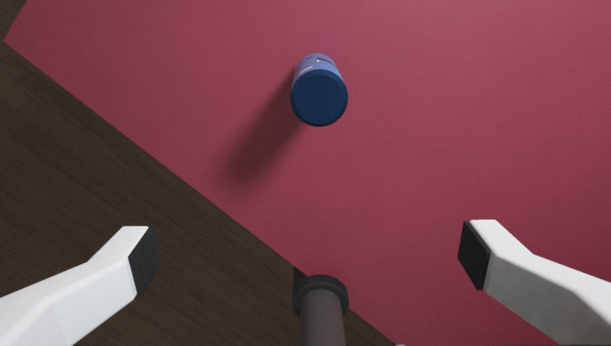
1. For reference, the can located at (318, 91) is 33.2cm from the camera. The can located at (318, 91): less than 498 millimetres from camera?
Yes
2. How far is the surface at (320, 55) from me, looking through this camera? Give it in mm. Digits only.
421
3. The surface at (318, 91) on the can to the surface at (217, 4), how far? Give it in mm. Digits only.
189
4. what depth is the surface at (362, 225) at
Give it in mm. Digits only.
545
